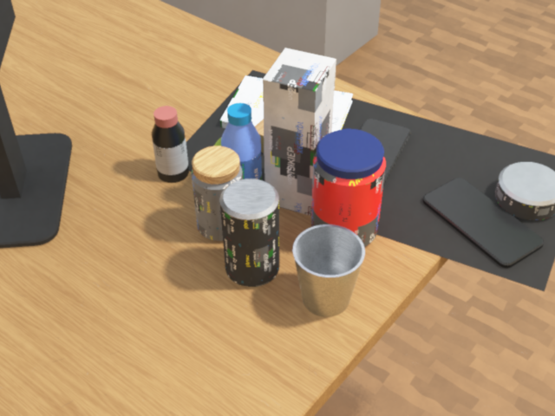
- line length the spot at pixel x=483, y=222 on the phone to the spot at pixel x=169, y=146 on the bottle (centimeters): 41.8
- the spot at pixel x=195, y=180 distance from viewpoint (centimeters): 91.9
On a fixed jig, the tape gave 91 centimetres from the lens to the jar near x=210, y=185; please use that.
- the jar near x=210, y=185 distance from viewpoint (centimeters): 91
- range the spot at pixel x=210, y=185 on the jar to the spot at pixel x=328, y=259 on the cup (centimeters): 16.4
